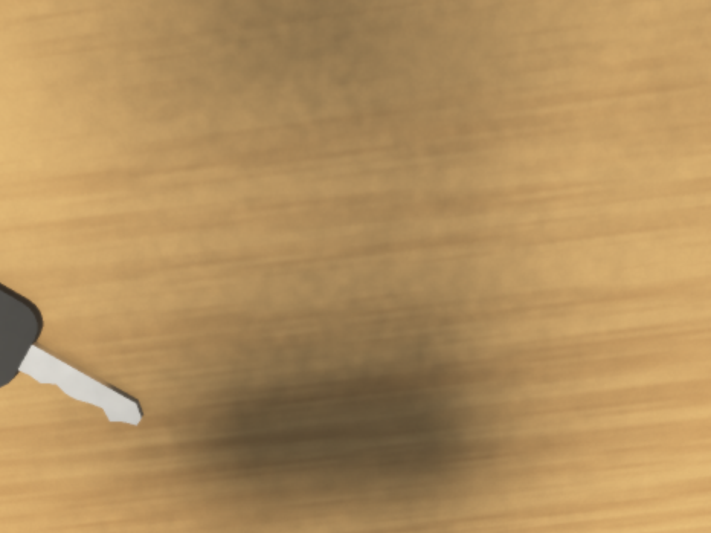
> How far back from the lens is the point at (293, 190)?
0.139 m
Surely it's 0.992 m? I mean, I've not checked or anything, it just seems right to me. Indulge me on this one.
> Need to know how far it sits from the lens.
0.139 m
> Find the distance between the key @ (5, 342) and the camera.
0.141 m
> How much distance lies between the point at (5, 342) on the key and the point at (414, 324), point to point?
0.097 m
